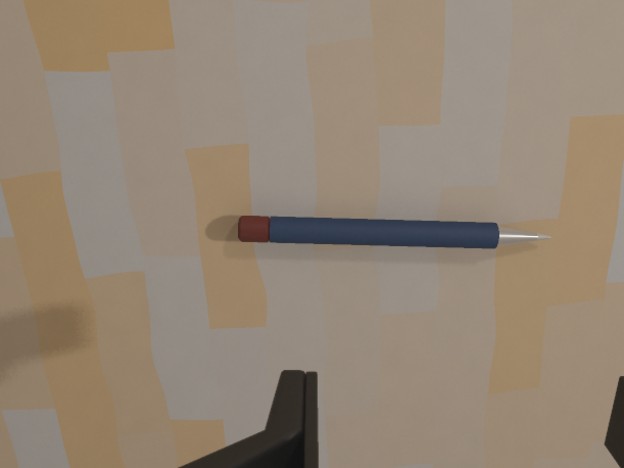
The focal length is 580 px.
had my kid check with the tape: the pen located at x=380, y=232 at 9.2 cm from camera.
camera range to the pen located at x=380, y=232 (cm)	9.2
